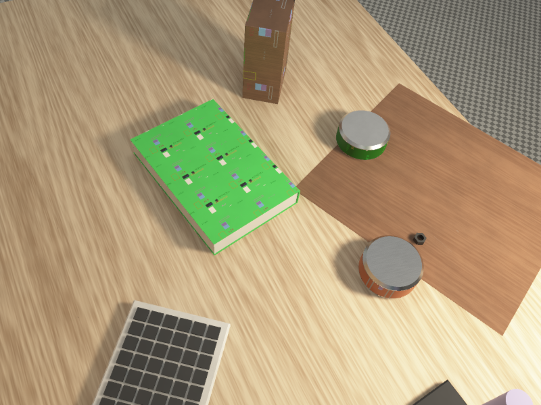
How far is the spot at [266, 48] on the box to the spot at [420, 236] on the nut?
37.2 centimetres
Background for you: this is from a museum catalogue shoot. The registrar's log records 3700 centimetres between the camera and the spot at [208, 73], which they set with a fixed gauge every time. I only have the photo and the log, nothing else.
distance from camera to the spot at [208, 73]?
That 3700 centimetres doesn't fit this picture. I'd estimate 91.8 centimetres.
